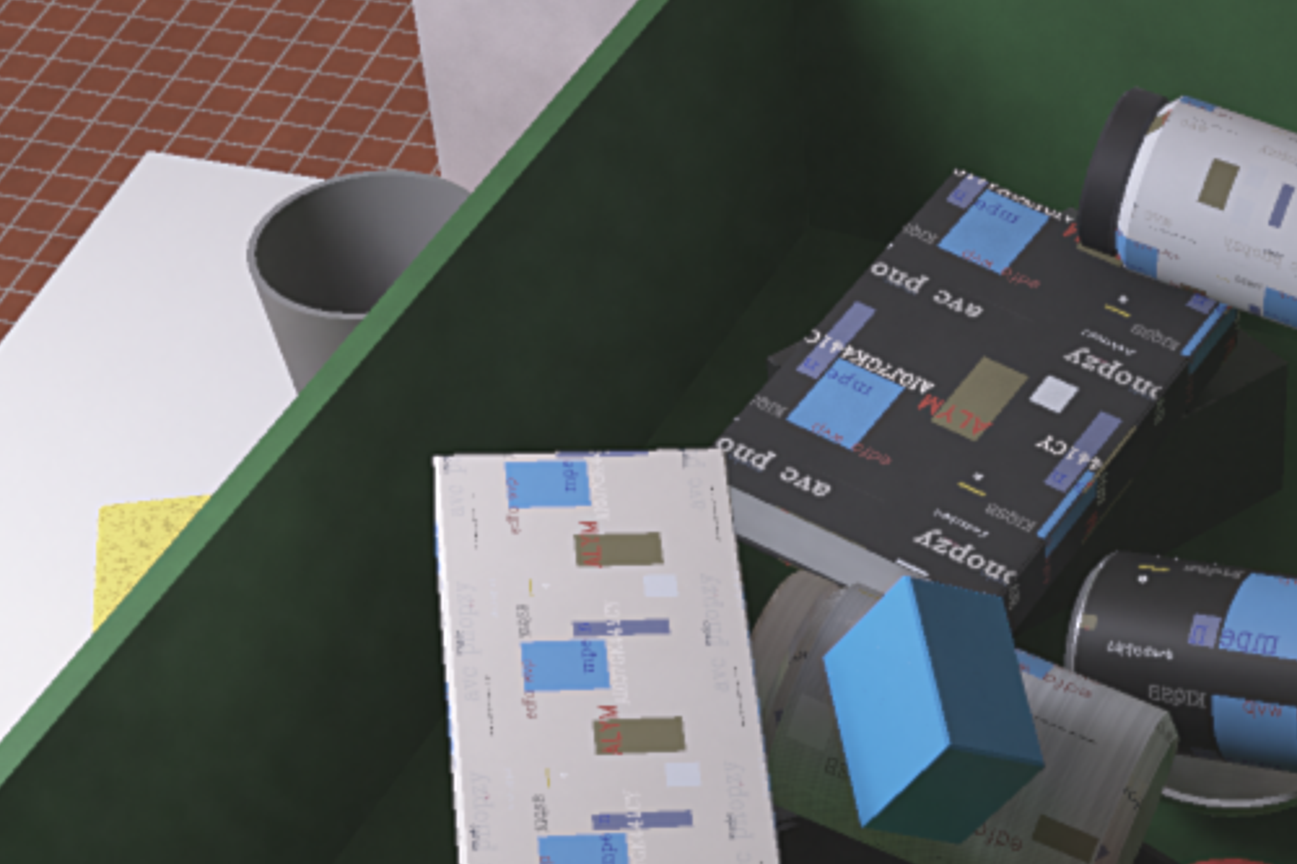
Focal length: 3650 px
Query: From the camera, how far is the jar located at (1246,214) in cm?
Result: roughly 125.9 centimeters
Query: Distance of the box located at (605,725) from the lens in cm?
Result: roughly 107.9 centimeters
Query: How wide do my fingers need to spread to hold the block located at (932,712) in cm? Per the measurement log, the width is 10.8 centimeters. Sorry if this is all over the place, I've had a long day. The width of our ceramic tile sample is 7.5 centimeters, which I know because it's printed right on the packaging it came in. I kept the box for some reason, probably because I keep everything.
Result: 10.8 centimeters
